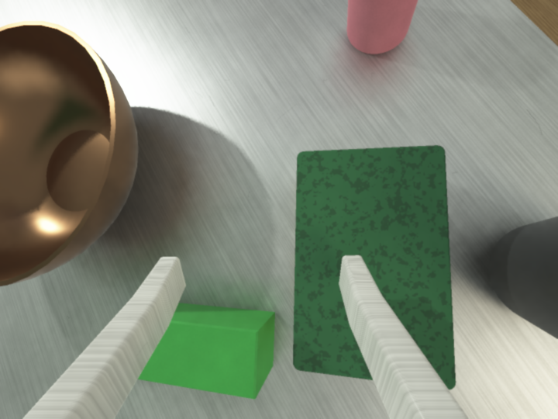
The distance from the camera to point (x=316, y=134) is 187 mm.
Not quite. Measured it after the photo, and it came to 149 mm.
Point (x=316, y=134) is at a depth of 149 mm.
